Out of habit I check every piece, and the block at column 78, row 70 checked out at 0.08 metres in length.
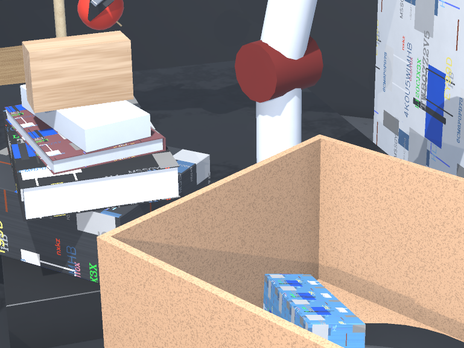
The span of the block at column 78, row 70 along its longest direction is 0.08 metres.
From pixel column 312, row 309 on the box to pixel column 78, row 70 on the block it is 0.26 metres.
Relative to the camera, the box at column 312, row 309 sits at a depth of 0.55 metres.
